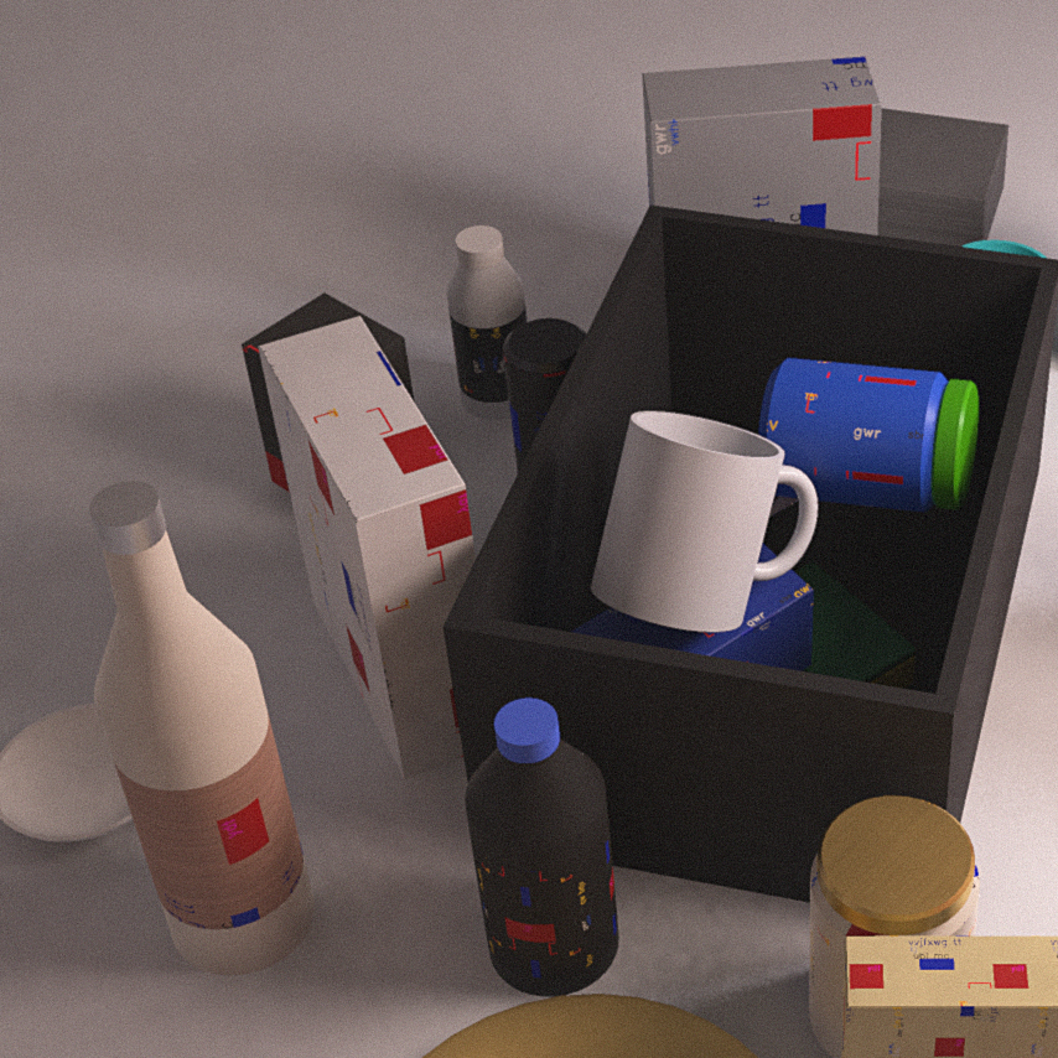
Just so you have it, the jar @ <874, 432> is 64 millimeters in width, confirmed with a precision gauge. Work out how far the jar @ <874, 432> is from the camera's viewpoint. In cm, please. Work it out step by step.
Actual span = 6.4 cm (your figure)
Edges: (860, 504), (874, 367)
Span in the image = sqrt((874 - 860)**2 + (504 - 367)**2) = 138 px
Focal length ~ 2140 px
Depth = focal length * actual span / span in the image = 2140 * 6.4 / 138 = 99.2 cm
